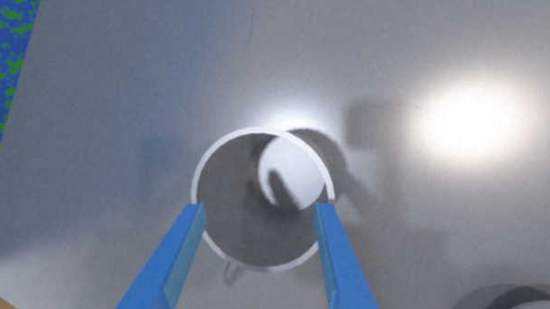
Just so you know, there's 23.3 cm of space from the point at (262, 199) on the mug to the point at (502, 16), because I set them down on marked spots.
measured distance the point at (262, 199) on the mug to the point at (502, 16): 23.3 cm
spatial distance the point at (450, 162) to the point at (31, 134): 41.9 cm
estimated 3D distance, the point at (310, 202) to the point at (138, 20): 23.9 cm
